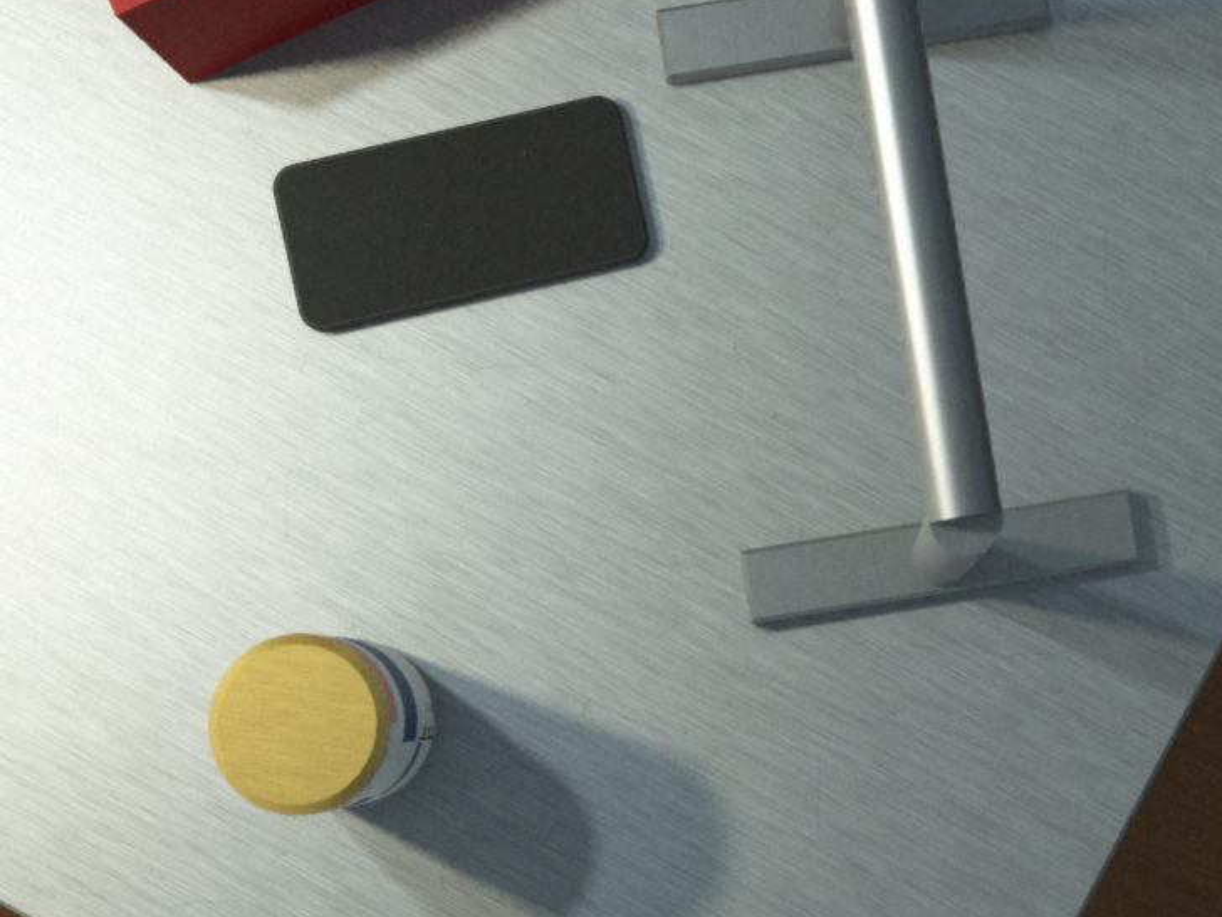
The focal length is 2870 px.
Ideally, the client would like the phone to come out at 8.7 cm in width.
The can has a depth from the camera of 103.9 cm.
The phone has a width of 7.1 cm.
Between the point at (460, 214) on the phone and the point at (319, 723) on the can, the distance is 23.7 cm.
